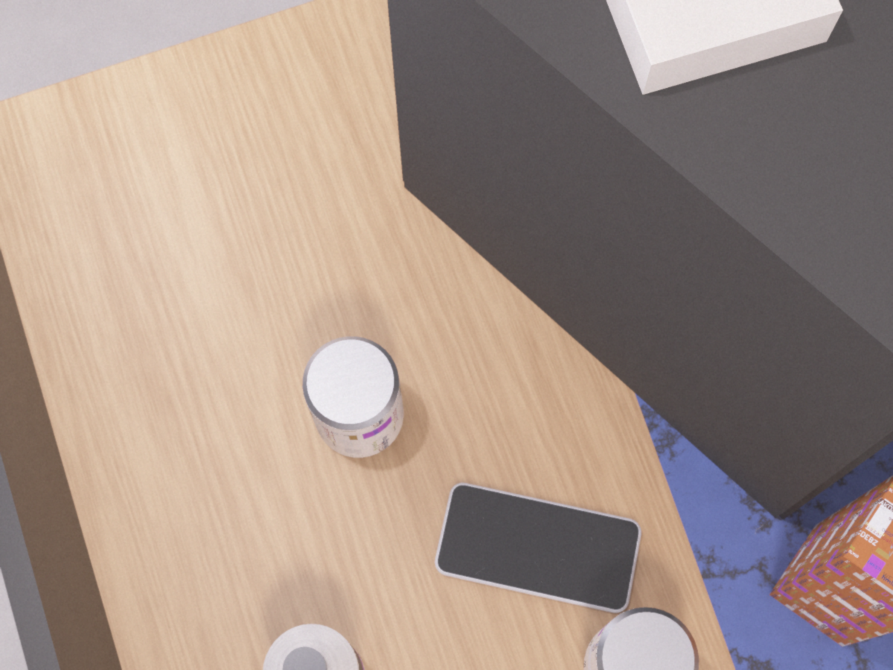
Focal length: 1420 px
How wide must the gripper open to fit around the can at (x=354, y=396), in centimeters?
~7.1cm.

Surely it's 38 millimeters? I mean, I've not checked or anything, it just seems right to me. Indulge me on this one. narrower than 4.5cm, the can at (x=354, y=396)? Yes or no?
No.

